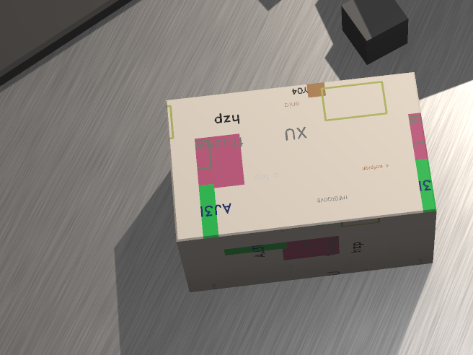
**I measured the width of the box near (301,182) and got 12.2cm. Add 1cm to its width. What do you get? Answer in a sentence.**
That would be 13.2cm.

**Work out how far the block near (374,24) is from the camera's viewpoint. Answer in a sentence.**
The camera sees the block near (374,24) at a depth of 88.9cm.

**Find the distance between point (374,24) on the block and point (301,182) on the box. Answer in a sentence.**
The vector from point (374,24) on the block to point (301,182) on the box has a length of 12.2cm.

